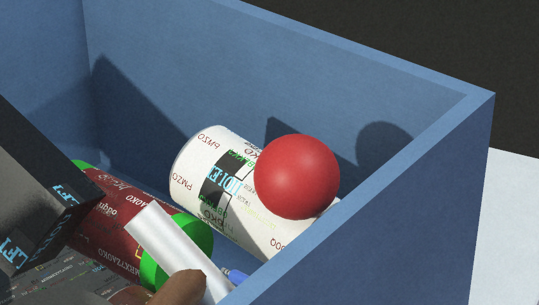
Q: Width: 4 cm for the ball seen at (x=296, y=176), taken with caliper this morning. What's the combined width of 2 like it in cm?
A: 8 cm
